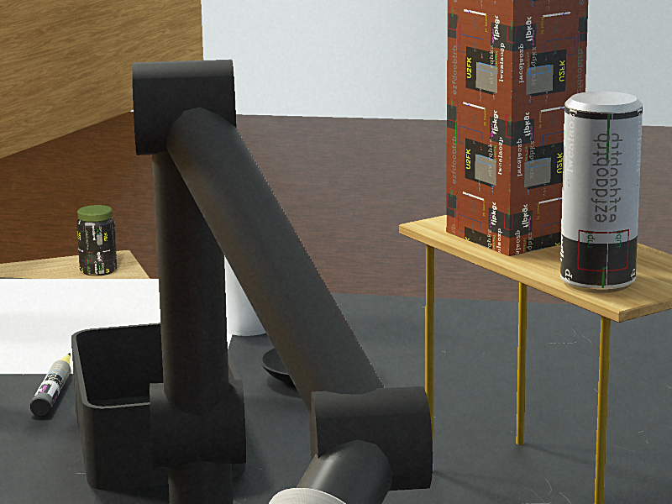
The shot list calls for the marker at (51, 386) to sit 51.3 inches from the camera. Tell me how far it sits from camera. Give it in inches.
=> Roughly 60.3 inches.
